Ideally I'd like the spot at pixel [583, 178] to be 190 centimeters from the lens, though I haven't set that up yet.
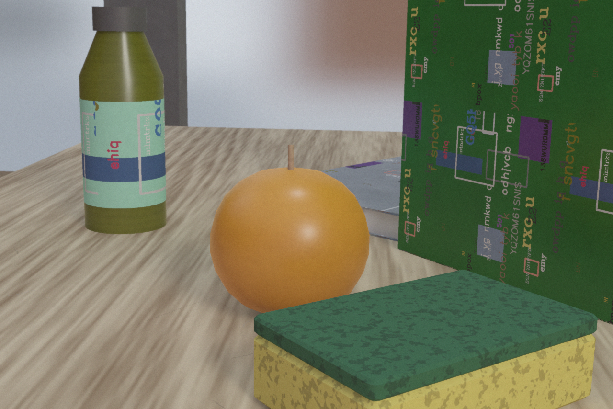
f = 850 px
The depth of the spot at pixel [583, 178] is 35.1 centimeters.
